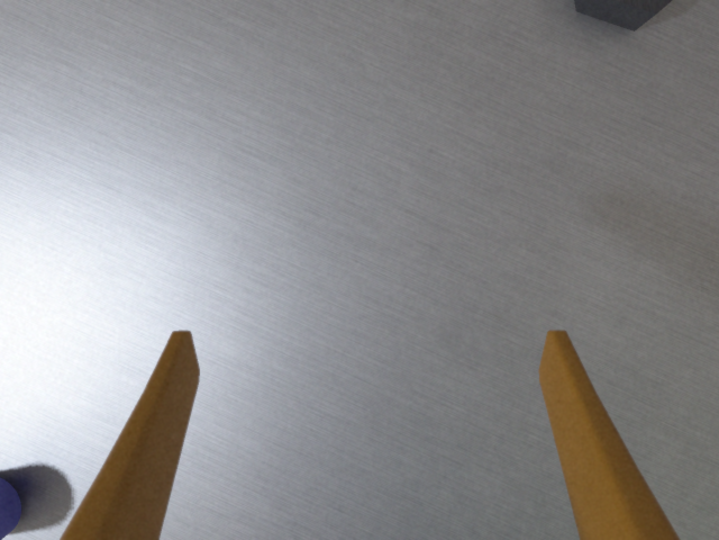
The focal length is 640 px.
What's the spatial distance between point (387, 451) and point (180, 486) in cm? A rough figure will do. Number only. 8
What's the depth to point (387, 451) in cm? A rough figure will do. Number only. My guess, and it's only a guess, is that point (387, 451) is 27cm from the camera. 25
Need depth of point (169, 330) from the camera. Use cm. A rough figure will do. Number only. 25
